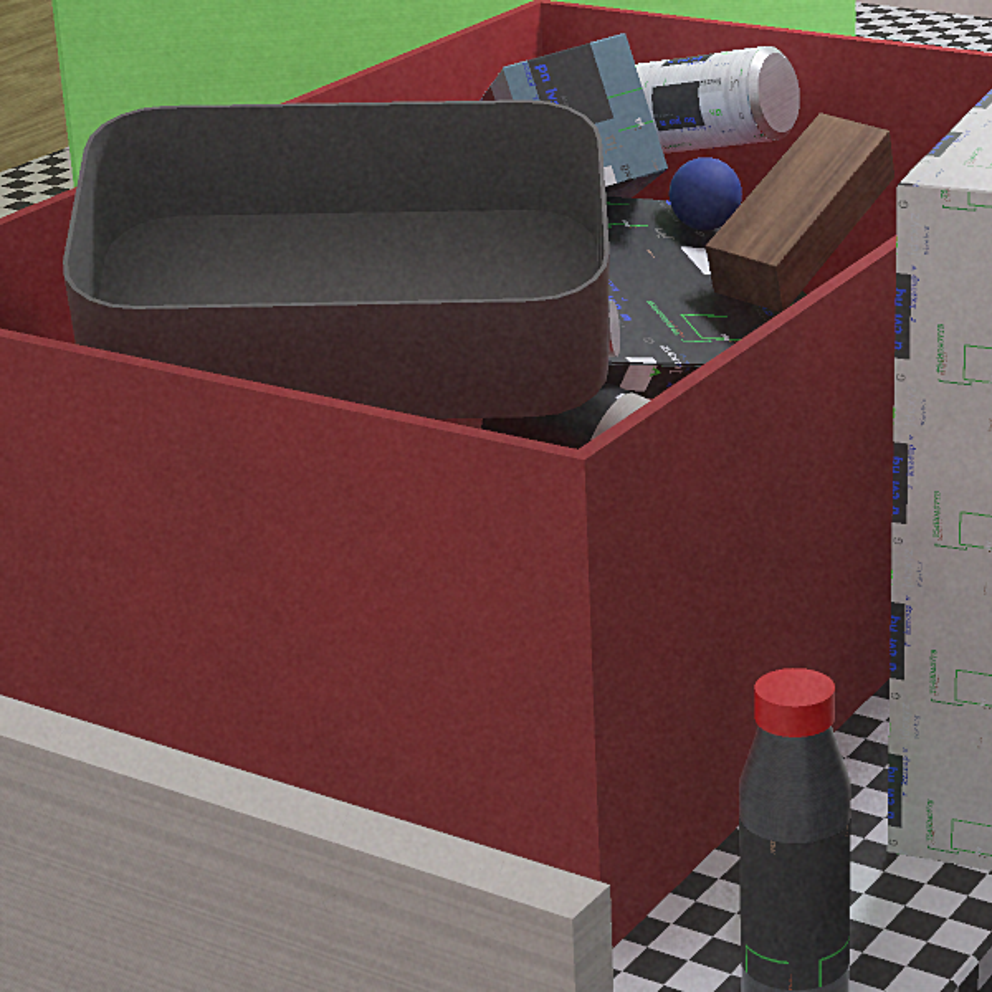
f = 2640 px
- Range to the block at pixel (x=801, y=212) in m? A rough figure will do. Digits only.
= 1.4
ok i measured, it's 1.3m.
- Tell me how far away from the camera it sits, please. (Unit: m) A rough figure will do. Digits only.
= 1.3
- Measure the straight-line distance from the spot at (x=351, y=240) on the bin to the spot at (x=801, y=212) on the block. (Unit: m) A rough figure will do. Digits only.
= 0.2
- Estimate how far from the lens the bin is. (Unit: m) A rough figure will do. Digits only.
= 1.2
